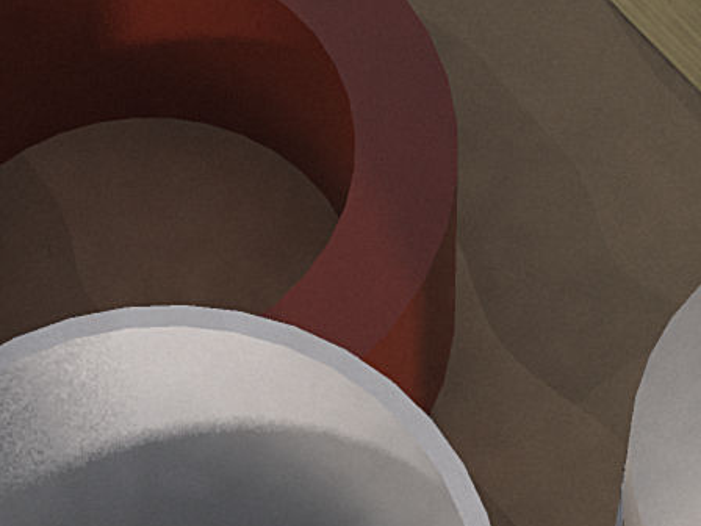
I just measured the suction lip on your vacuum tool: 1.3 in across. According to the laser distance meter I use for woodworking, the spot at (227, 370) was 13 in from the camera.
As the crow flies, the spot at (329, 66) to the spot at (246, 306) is 2 in.
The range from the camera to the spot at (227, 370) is 13 in.
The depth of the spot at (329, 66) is 16.3 in.
